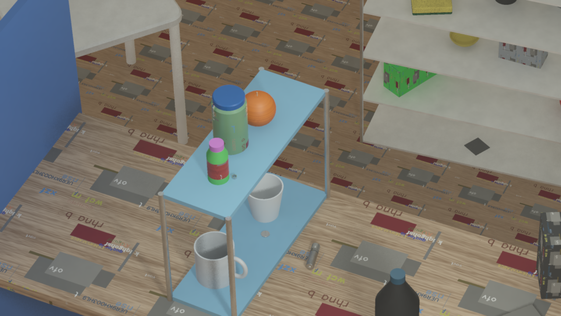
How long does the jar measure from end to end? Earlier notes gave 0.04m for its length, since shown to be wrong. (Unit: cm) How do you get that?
Distance ≈ 441.7 cm
Opposite edges: (228, 84), (231, 154)
Apparent span = √((231 - 228)² + (154 - 84)²) = 70 px
Focal length ≈ 2160 px
Actual span = distance · apparent span / focal length = 441.7 · 70 / 2160 = 14.3 cm
